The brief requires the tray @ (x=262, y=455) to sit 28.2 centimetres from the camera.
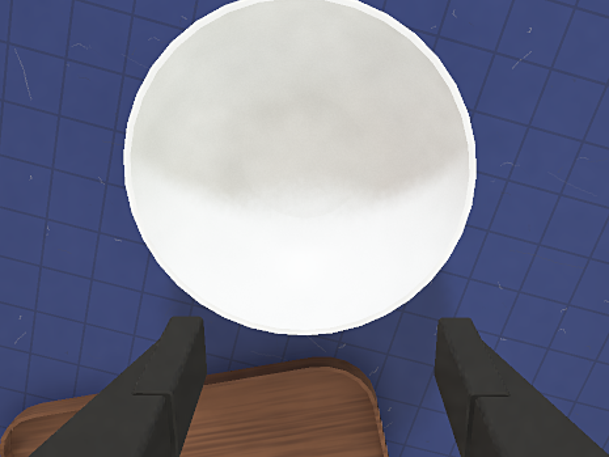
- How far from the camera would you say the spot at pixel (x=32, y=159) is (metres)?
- 0.307m
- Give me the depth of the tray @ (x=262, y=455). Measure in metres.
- 0.36m
